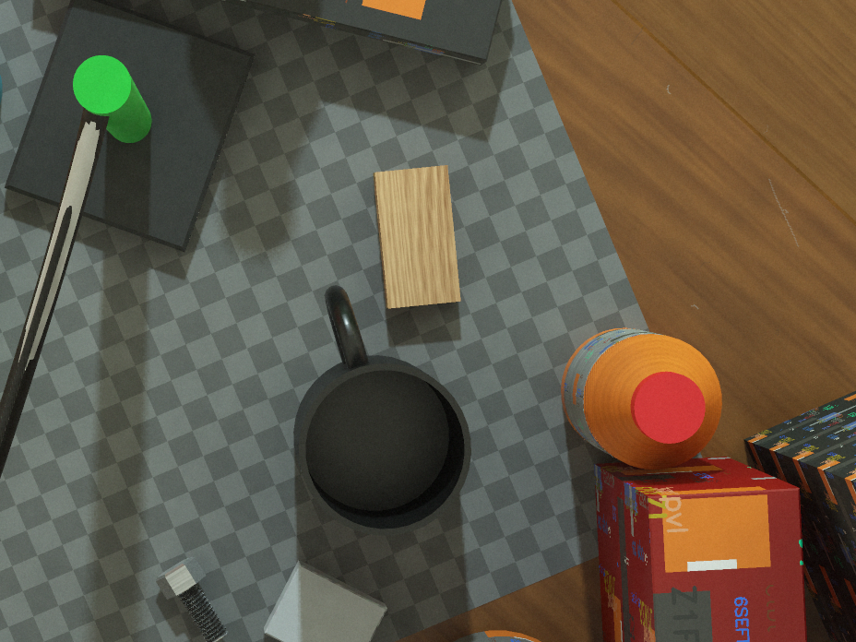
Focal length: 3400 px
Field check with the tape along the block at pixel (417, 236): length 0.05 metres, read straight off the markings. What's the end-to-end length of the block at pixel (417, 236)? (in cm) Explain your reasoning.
Actual span = 5.0 cm (from the question)
So the length is 5.0 cm.
